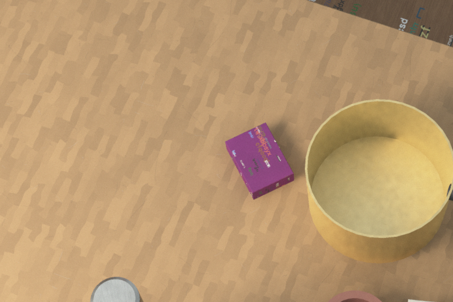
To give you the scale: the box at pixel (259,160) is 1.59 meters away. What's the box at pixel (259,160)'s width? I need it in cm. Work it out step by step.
Depth ≈ 159.0 cm (from the question)
Edge pixels: (238, 172), (280, 149)
Span in pixels = sqrt((280 - 238)^2 + (172 - 149)^2) = 48 px
Focal length ≈ 1260 px
True span = depth * span in pixels / focal length = 159.0 * 48 / 1260 = 6.1 cm
